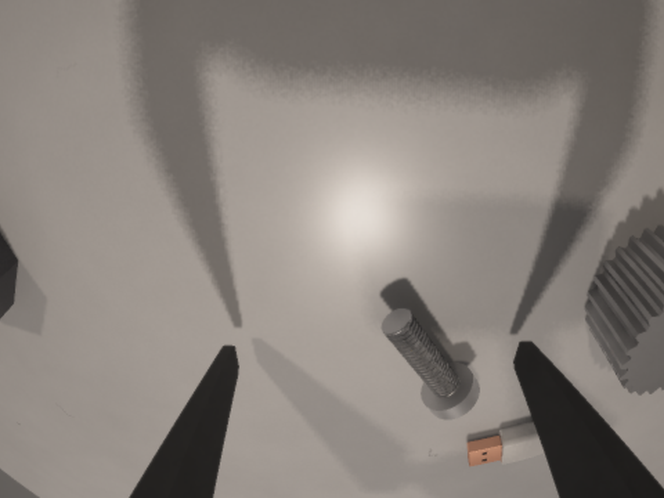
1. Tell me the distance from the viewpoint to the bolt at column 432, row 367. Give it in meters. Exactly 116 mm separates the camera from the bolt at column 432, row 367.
0.116 m
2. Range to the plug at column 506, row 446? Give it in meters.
about 0.148 m
